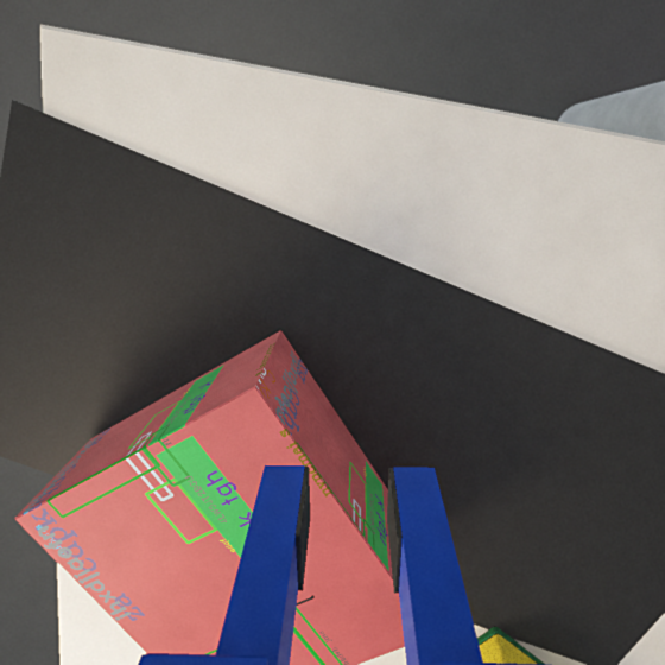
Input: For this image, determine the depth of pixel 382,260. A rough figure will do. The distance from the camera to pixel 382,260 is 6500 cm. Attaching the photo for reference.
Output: I think there's been a mix-up: it looks like 29 cm, not 6500 cm.
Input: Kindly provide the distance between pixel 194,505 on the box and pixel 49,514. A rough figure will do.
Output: That's roughly 8 cm.
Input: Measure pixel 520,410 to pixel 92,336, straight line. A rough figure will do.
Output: Approximately 29 cm.
